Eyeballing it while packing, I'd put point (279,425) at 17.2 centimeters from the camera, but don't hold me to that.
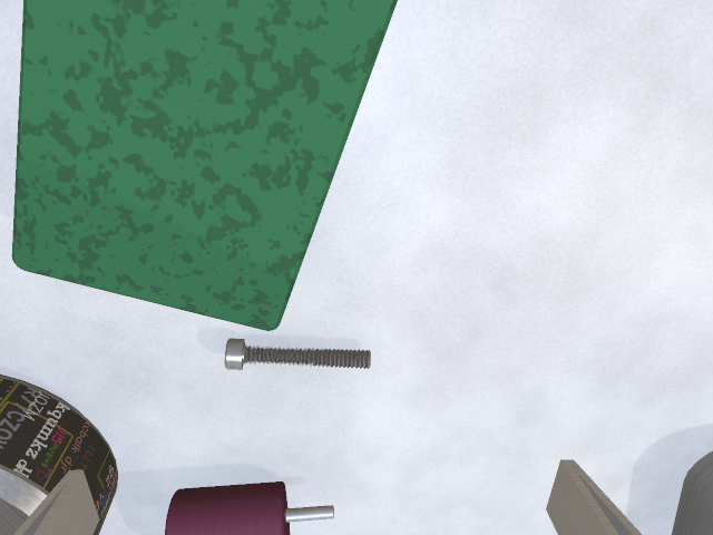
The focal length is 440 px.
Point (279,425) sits 15.5 centimeters from the camera.
